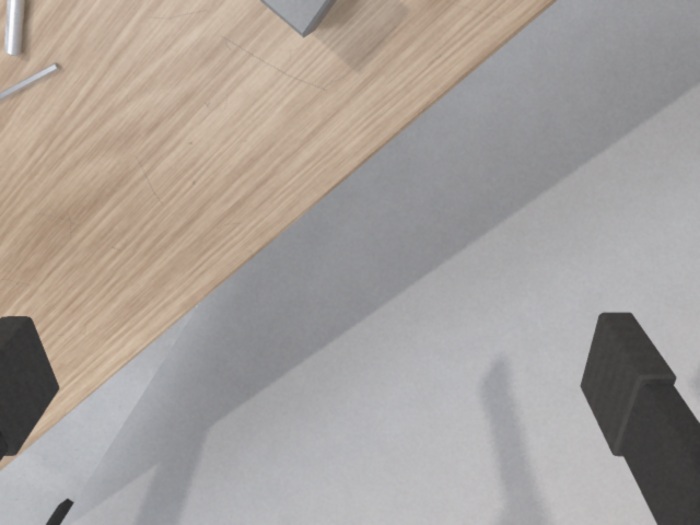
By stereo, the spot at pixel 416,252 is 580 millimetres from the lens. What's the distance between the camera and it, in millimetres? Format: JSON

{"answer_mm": 580}

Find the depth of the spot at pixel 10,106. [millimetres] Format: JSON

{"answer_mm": 297}

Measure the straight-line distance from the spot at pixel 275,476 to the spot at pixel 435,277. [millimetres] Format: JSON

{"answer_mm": 220}

